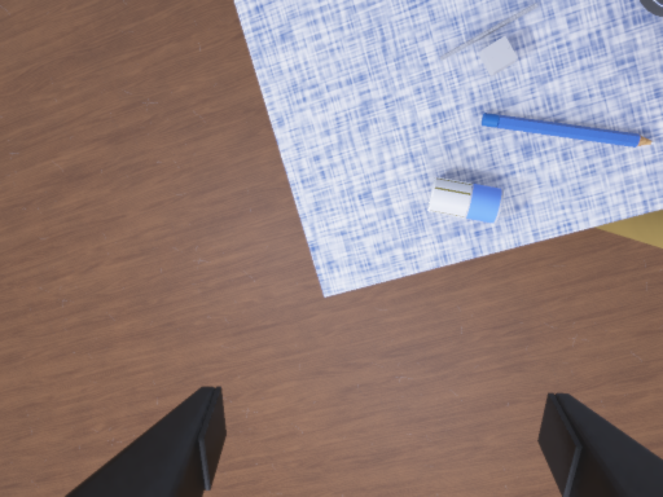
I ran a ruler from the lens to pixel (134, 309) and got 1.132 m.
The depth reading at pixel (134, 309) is 1.132 m.
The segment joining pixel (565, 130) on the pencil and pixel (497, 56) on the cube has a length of 0.071 m.
